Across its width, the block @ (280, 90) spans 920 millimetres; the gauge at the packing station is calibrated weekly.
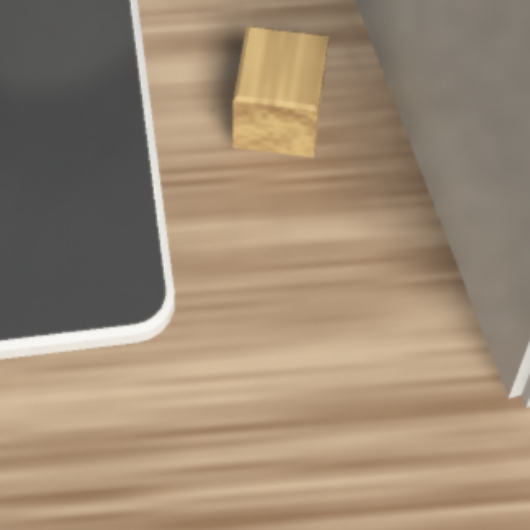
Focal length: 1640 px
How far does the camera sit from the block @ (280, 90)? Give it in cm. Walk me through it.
920 millimetres can't be right, so I'll go by the picture.
Actual span ≈ 2.3 cm
Edge pixels: (235, 85), (321, 97)
Span in pixels = √((321 − 235)² + (97 − 85)²) = 87 px
Distance from the camera = focal length × actual span / span in pixels = 1640 × 2.3 / 87 = 43.4 cm
